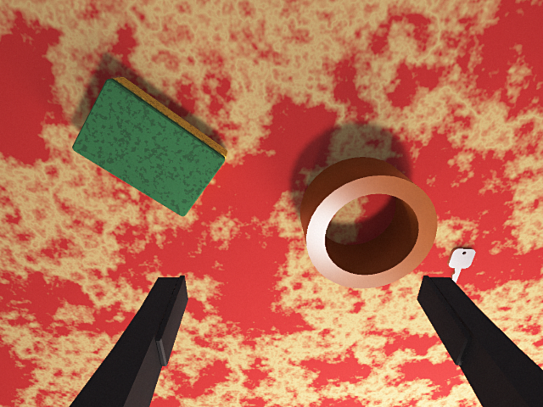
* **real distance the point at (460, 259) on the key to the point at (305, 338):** 0.19 meters
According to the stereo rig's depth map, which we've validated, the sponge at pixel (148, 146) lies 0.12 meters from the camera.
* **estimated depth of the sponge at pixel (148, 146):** 0.12 meters
